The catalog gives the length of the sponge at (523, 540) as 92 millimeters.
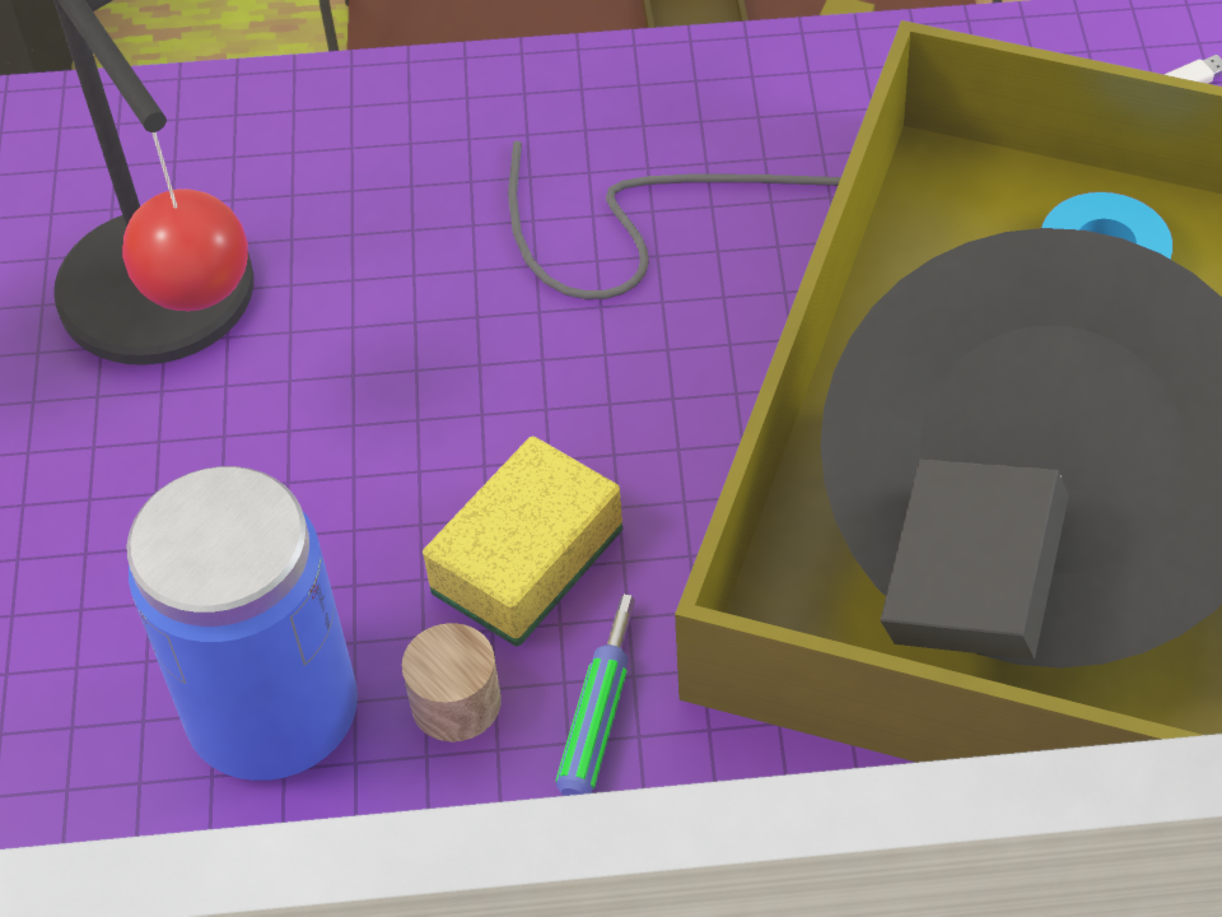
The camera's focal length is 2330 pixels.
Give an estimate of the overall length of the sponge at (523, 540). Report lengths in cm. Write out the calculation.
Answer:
True span = 9.2 cm (your figure)
Answer: 9.2 cm
